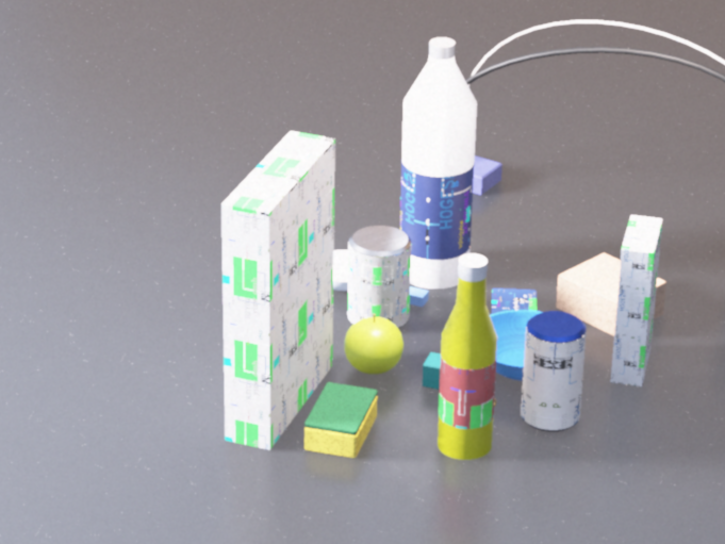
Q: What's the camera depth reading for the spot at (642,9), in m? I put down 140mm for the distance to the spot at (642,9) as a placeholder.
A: Depth: 3.6 m.
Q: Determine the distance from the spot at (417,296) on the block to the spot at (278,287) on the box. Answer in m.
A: It's about 0.38 m.
